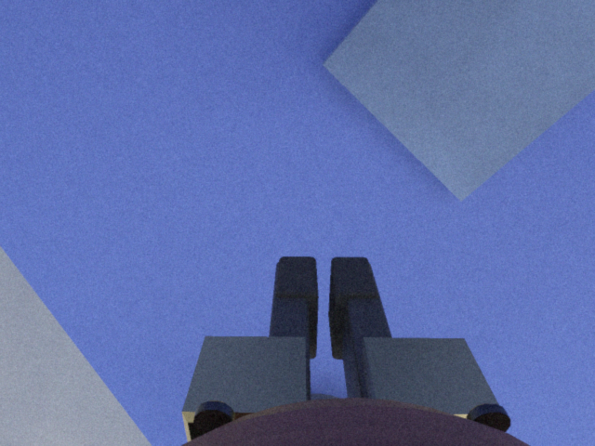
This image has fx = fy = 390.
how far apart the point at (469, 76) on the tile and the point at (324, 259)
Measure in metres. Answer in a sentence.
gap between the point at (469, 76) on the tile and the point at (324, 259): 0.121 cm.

0.121 cm can't be right. It looks like about 0.121 meters.

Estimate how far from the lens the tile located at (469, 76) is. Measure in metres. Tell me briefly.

0.174 meters from the camera.

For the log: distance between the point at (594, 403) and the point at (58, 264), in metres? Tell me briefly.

Estimated: 0.378 meters.

